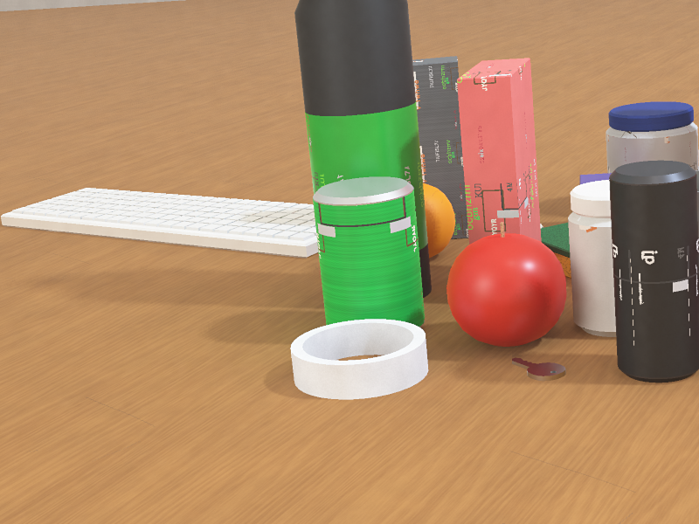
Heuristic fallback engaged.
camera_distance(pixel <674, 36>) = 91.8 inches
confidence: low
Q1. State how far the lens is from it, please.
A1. about 98.8 inches

